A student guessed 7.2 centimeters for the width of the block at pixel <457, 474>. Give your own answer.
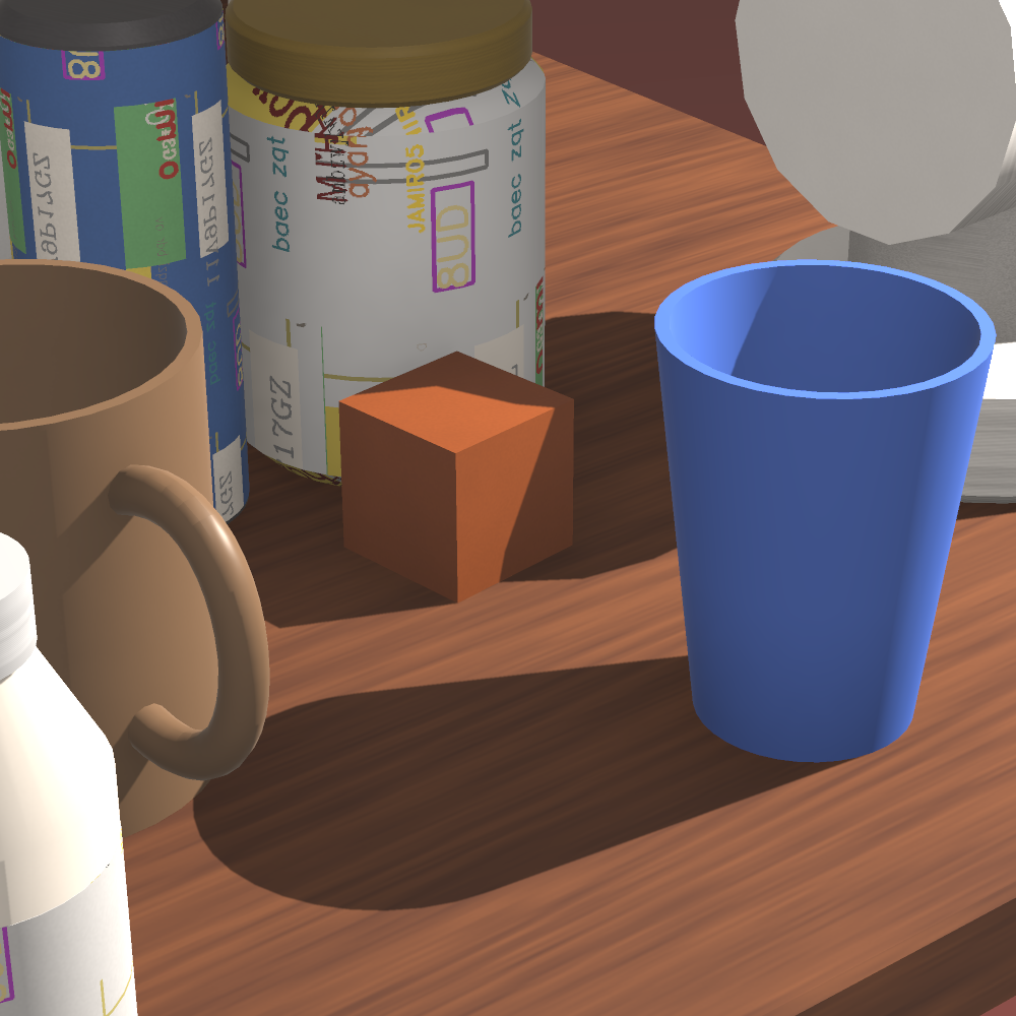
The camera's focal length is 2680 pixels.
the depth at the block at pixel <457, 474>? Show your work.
True size: about 5.6 cm
Edges: (341, 481), (572, 472)
Apparent size = sqrt((572 - 341)^2 + (481 - 472)^2) = 231 px
Distance = focal length * true size / apparent size = 2680 * 5.6 / 231 = 65.0 cm
